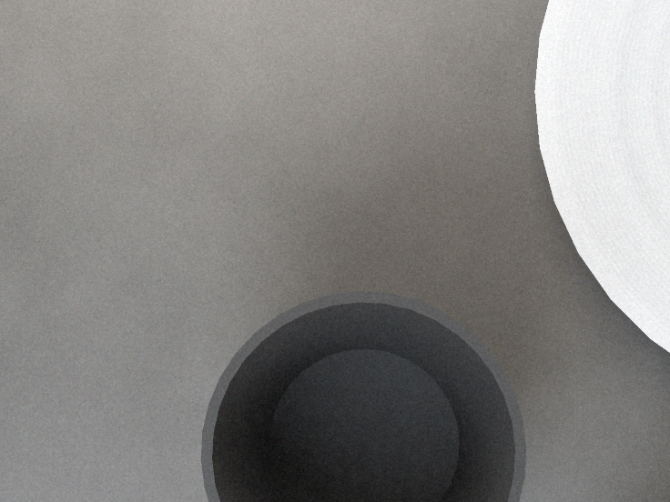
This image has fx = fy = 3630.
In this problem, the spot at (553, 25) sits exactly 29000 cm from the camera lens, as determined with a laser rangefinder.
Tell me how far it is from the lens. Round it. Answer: About 104 cm, going by the photo. Is 29000 cm a typo?
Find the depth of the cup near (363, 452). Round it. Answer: I'd say 105 cm.
